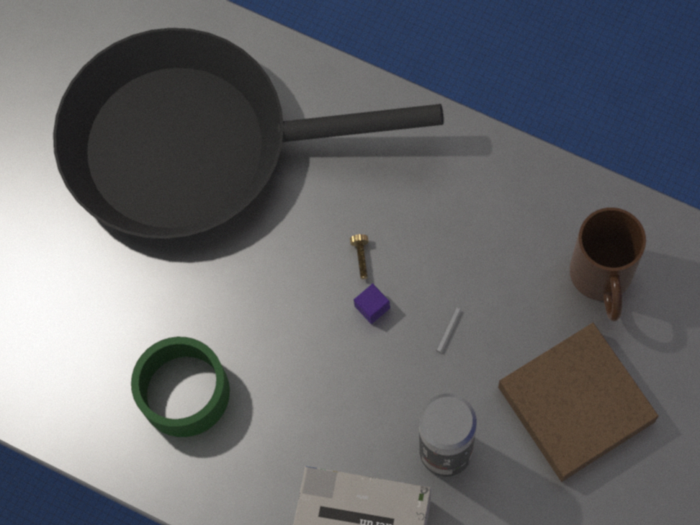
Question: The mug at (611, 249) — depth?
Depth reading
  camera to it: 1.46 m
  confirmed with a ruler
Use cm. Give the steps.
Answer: Depth = 146.0 cm (your figure)
So the depth is 146.0 cm.
